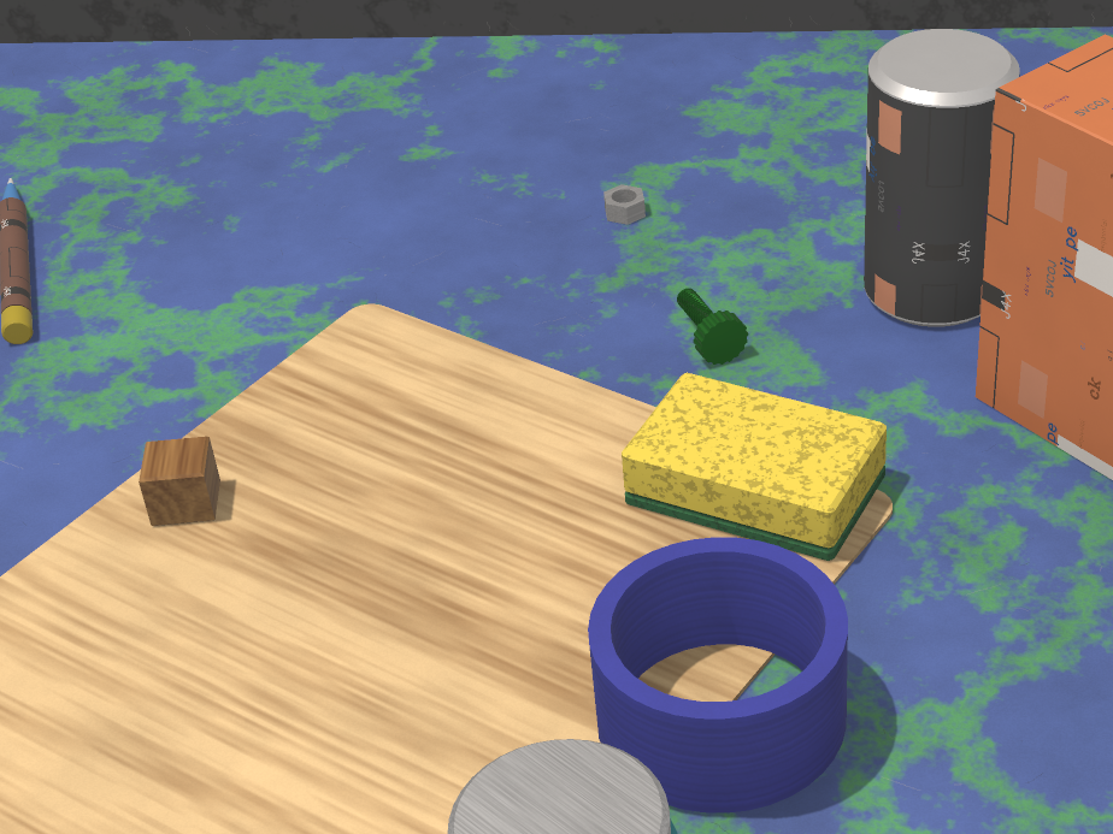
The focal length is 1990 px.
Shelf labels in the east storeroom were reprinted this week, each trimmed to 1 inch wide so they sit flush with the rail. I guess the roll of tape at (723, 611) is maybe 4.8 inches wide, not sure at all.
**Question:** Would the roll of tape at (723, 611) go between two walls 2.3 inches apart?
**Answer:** No.

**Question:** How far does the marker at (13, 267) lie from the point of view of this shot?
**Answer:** It's about 37.3 inches away.

